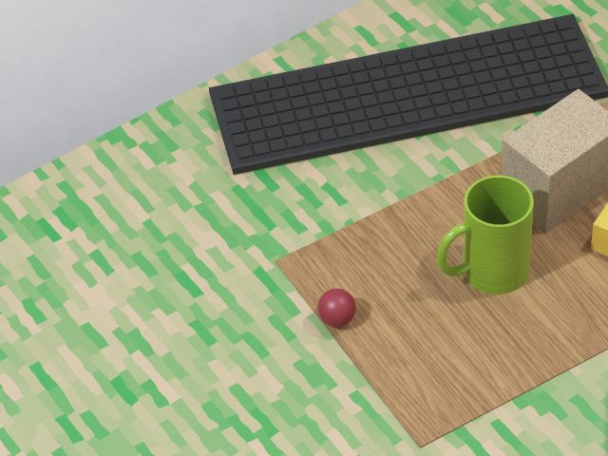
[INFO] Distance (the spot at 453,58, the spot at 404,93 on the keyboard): 0.08 m
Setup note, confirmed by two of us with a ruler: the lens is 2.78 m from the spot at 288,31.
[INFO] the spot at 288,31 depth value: 2.78 m
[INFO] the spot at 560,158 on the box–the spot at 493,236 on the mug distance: 0.14 m
